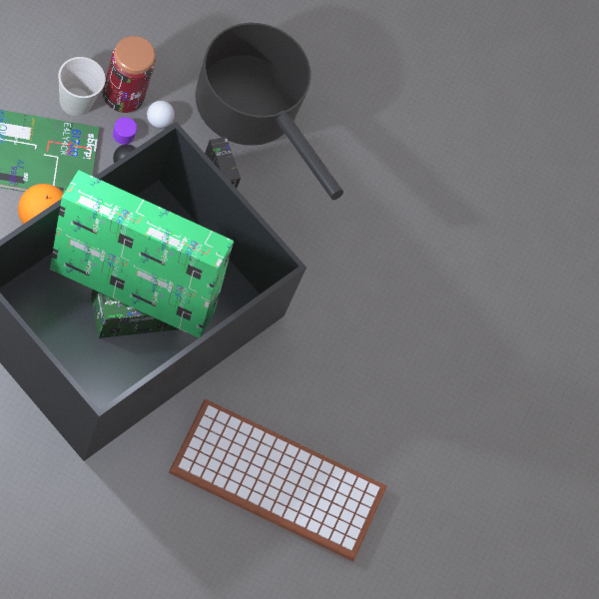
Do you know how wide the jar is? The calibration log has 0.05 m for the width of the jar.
0.05 m

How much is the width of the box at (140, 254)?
around 0.2 m

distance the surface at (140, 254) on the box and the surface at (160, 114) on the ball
around 0.3 m

